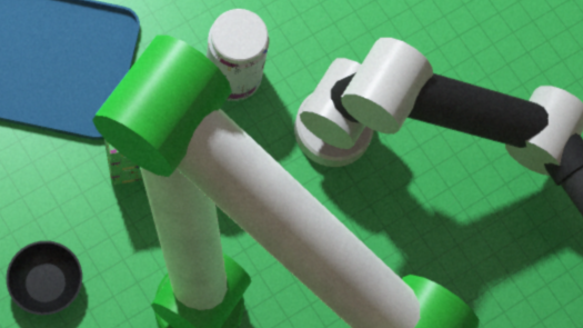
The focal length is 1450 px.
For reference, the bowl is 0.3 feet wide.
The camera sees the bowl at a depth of 5.9 feet.
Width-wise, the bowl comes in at 0.3 feet.
